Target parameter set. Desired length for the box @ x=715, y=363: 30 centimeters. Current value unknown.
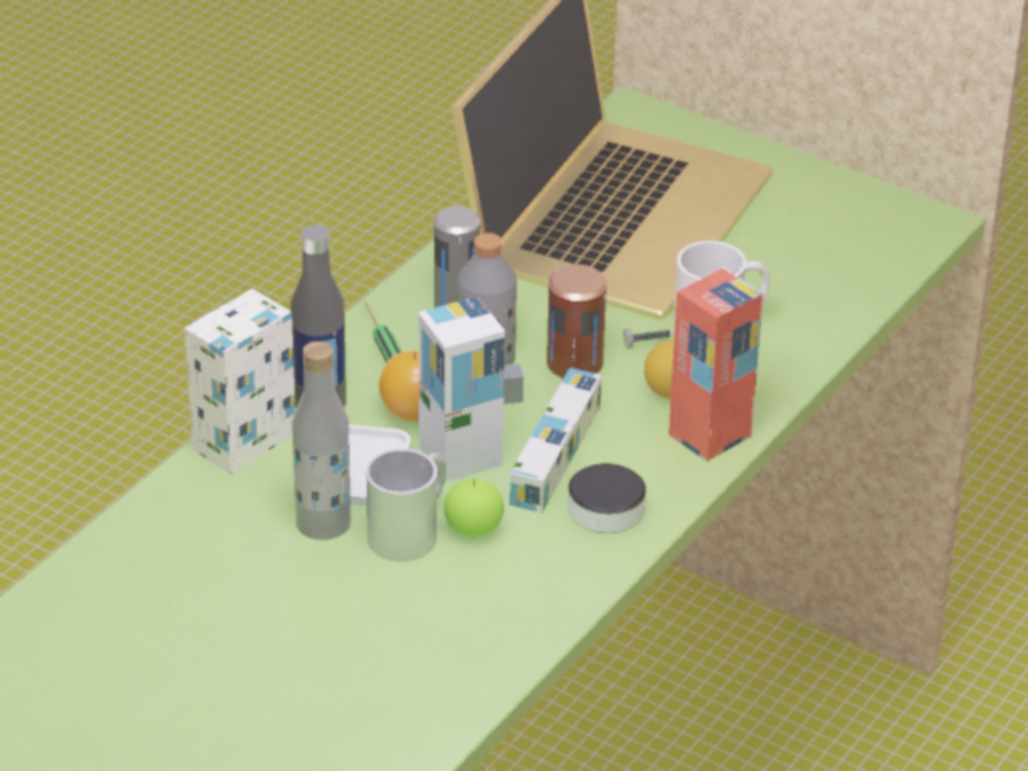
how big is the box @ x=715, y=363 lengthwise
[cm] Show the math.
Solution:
Distance ≈ 325.5 cm
Opposite edges: (708, 461), (721, 269)
Size in the image = √((721 − 708)² + (461 − 269)²) = 192 px
Focal length ≈ 2980 px
True size = distance × size in the image ÷ focal length = 325.5 × 192 ÷ 2980 = 21.0 cm
